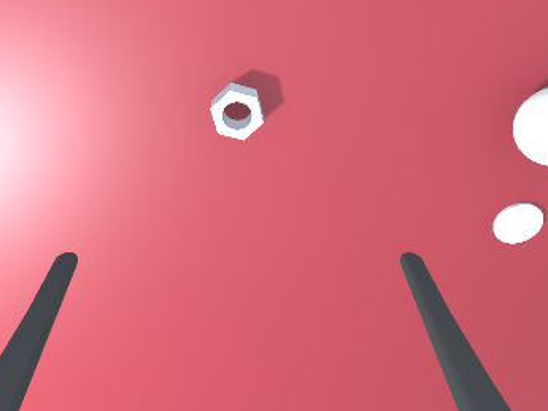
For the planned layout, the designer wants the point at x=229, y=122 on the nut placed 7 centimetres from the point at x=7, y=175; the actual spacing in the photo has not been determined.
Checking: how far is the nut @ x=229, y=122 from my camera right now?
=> 20.7 centimetres
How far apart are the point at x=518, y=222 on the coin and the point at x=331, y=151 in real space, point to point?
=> 10 centimetres
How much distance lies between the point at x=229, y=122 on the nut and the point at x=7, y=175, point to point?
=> 10.7 centimetres
